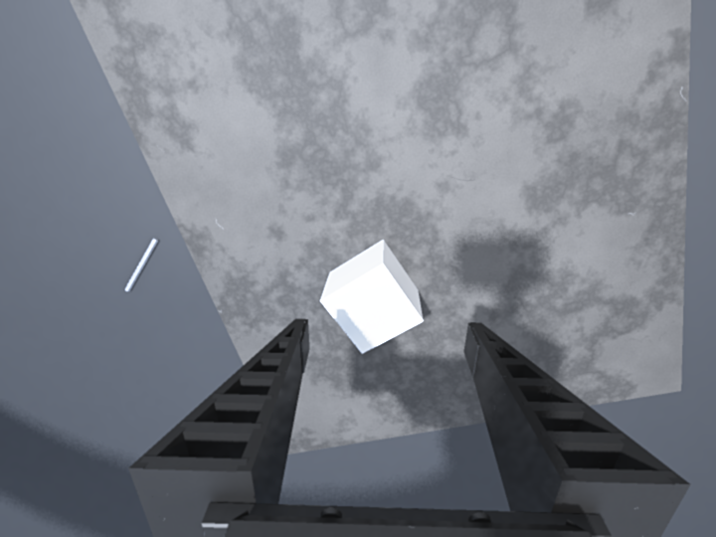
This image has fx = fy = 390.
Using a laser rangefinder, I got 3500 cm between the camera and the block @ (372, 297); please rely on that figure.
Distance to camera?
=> That 3500 cm doesn't fit this picture. I'd estimate 22.4 cm.
